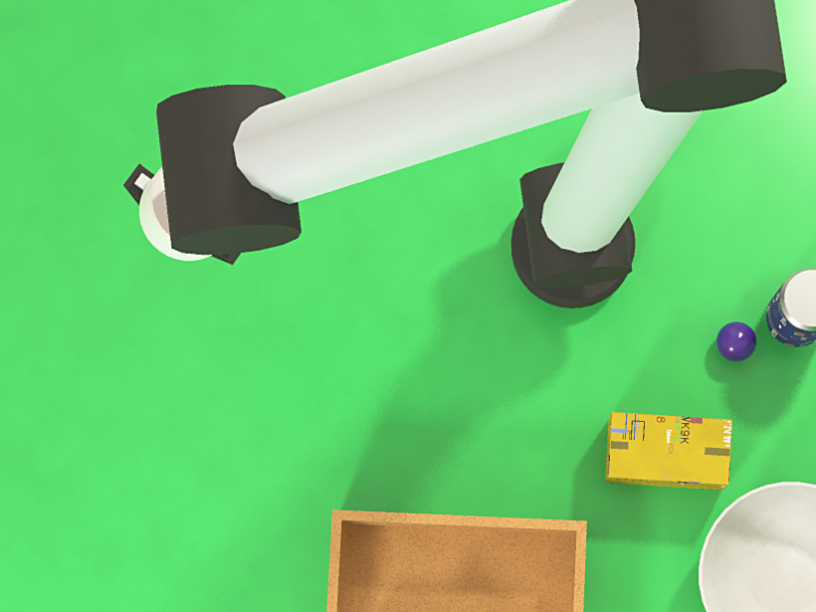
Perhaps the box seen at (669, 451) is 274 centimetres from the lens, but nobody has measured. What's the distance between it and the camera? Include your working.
Actual size ≈ 12.6 cm
Endpoints: (607, 447), (730, 455)
Apparent size = √((730 - 607)² + (455 - 447)²) = 123 px
Focal length ≈ 1990 px
Distance from the camera = focal length × actual size / apparent size = 1990 × 12.6 / 123 = 203.9 cm
